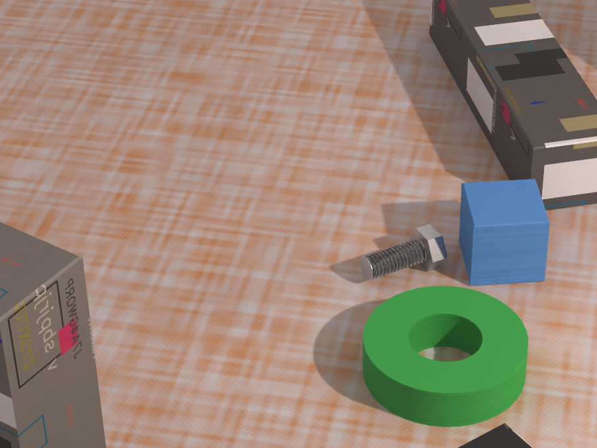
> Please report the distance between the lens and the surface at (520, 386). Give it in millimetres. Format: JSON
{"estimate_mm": 682}
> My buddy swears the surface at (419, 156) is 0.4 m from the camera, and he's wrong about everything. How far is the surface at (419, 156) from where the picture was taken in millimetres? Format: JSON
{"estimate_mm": 835}
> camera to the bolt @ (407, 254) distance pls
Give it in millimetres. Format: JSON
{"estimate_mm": 746}
